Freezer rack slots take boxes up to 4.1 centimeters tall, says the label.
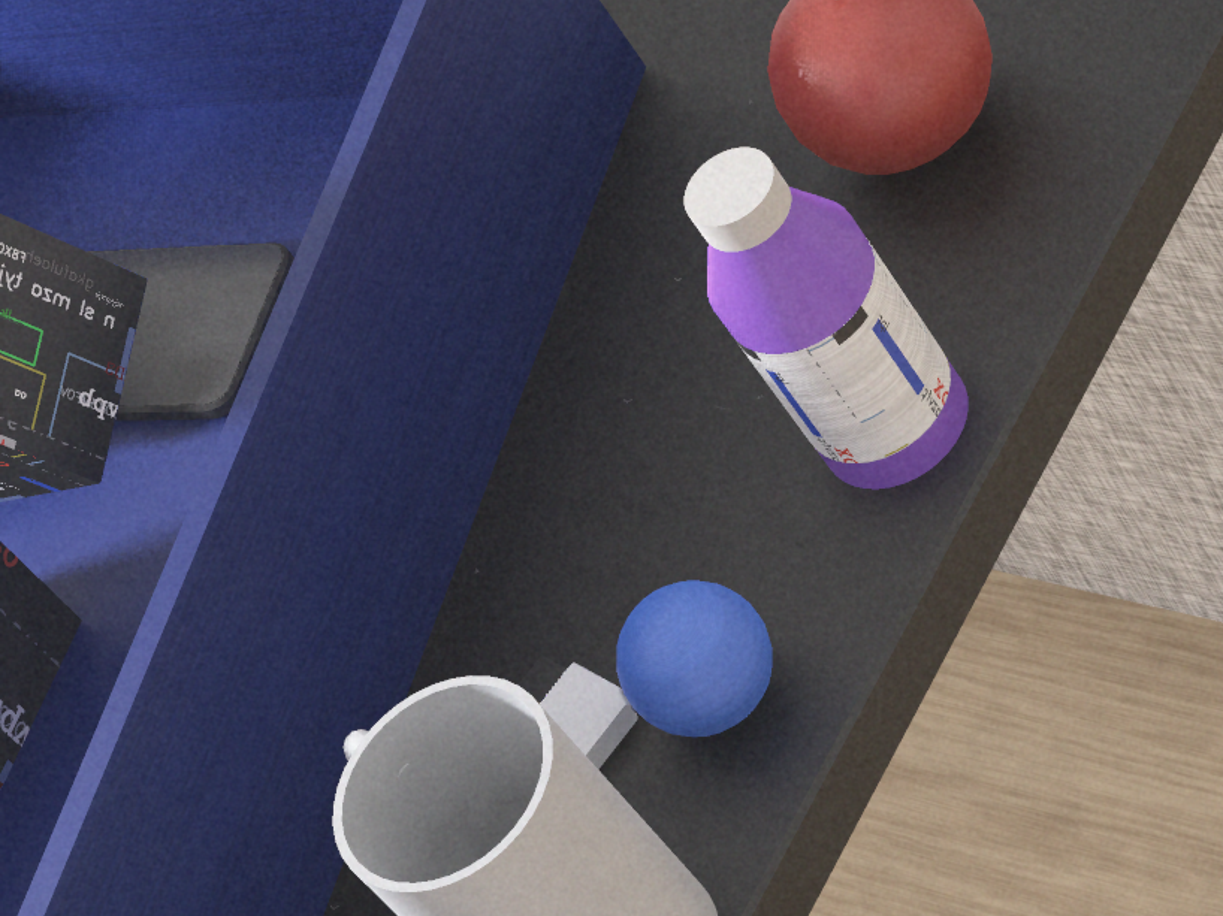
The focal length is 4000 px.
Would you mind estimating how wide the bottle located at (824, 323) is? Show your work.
Distance from the camera: about 123.8 cm
Endpoints: (752, 362), (885, 267)
Span in the image = sqrt((885 - 752)^2 + (362 - 267)^2) = 163 px
Real span = distance from the camera * span in the image / focal length = 123.8 * 163 / 4000 = 5.0 cm
